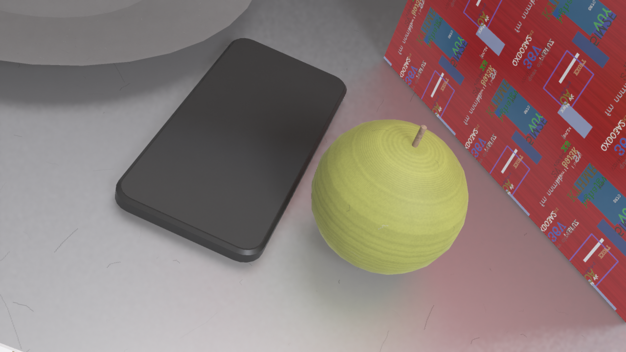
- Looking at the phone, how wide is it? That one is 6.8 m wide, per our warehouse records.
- Roughly 6.8 cm. The 6.8 m figure must have the wrong number or unit.
